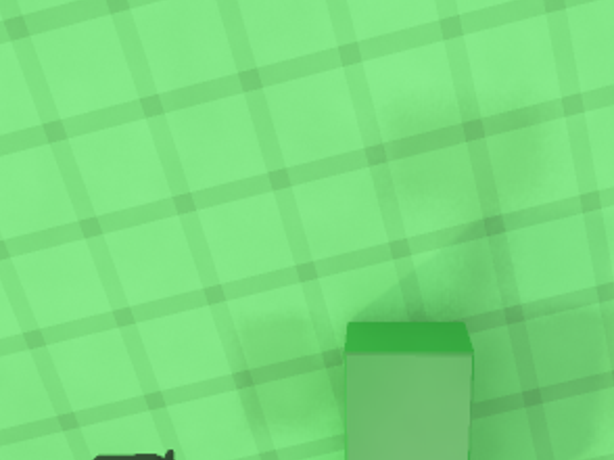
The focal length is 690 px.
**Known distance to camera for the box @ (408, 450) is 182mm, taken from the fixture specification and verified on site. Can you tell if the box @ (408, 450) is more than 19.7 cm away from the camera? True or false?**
False.

